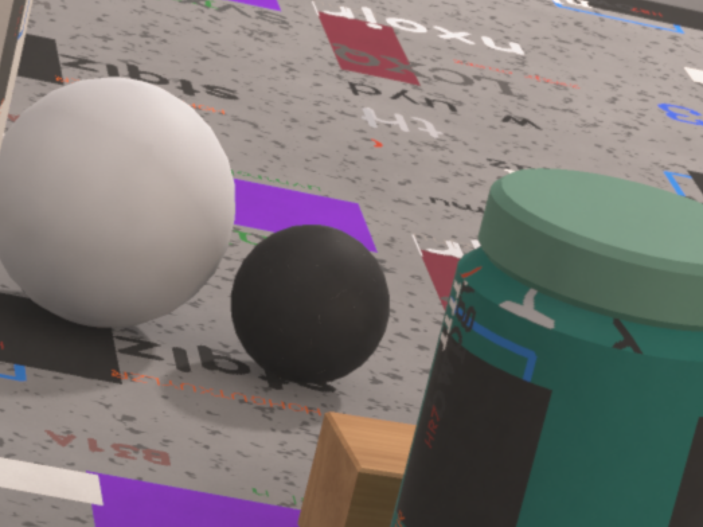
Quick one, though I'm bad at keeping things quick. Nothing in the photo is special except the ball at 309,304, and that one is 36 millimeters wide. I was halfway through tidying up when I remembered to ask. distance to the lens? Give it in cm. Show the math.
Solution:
Real size ≈ 3.6 cm (your figure)
Endpoints: (231, 304), (389, 304)
Apparent size = 389 − 231 = 158 px
Focal length ≈ 4200 px
Distance from the camera = focal length × real size / apparent size = 4200 × 3.6 / 158 = 95.7 cm
